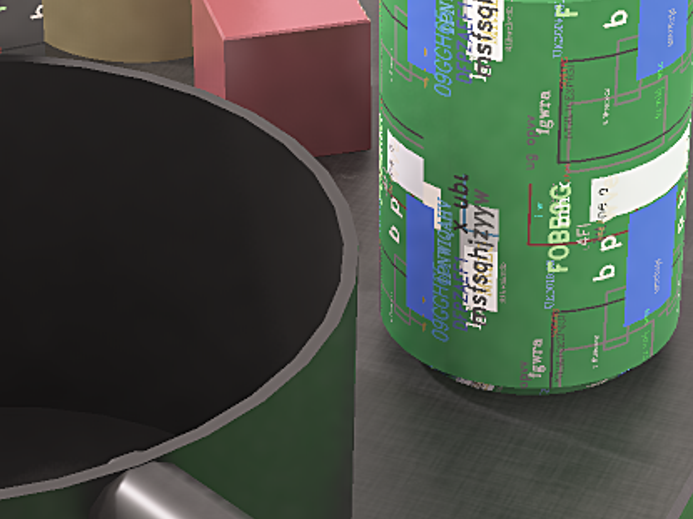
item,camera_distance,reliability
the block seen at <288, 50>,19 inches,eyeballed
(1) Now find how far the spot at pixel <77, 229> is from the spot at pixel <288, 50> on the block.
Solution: Approximately 5.2 inches.
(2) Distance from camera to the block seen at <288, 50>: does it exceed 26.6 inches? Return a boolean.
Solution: True
